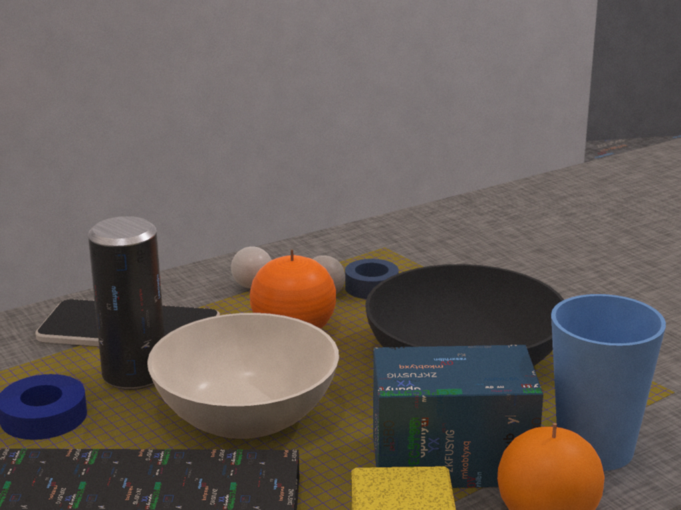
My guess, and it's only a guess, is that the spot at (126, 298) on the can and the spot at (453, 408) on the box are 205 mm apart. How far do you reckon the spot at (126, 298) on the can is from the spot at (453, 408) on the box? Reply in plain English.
The distance is about 278 mm.

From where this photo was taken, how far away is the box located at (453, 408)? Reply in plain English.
812 mm.

